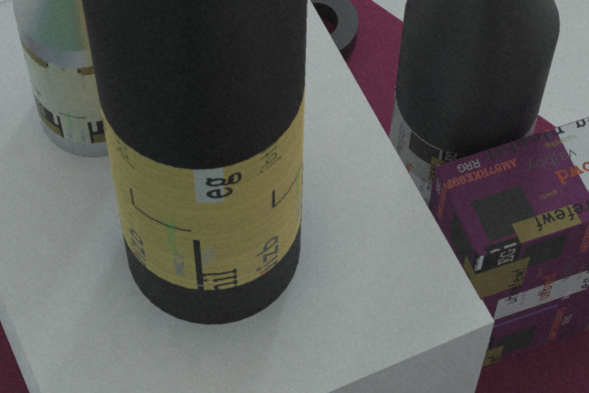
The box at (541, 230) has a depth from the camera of 93.6 cm.
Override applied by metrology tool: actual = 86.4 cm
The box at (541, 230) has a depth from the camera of 86.4 cm.
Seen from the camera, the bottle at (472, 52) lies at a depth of 83.5 cm.
